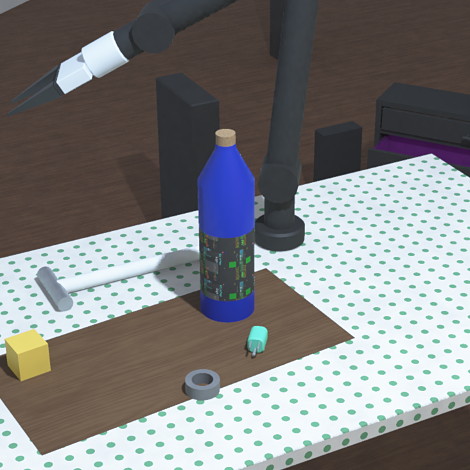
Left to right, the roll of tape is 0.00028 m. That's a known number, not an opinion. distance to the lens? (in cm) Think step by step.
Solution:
0.00028 m can't be right, so I'll go by the picture.
Real size ≈ 4.8 cm
Opposite edges: (185, 384), (219, 384)
Size in pixels = 219 − 185 = 34 px
Focal length ≈ 1150 px
Distance from the camera = focal length × real size / size in pixels = 1150 × 4.8 / 34 = 162.4 cm
